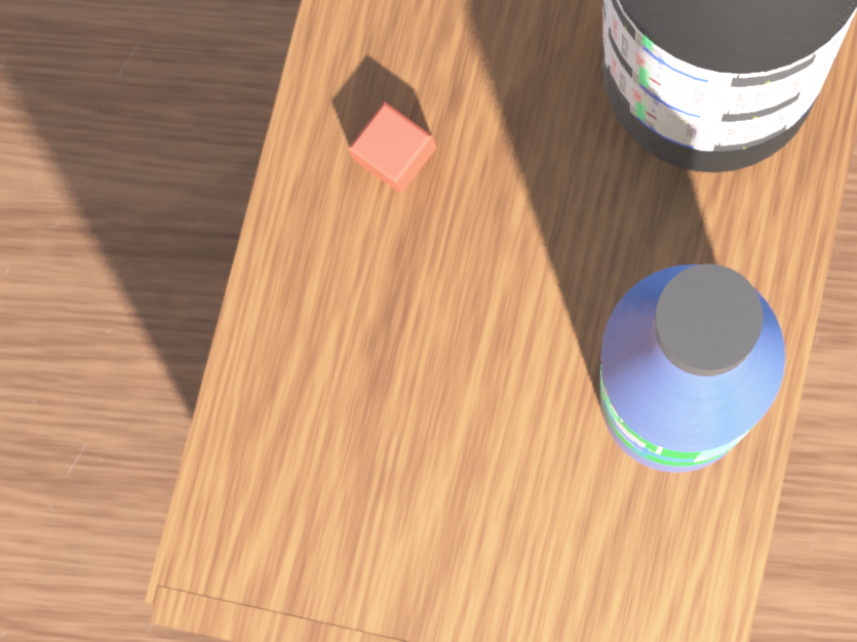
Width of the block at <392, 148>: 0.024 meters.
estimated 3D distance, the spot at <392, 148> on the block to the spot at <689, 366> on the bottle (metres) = 0.231
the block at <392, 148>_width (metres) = 0.024
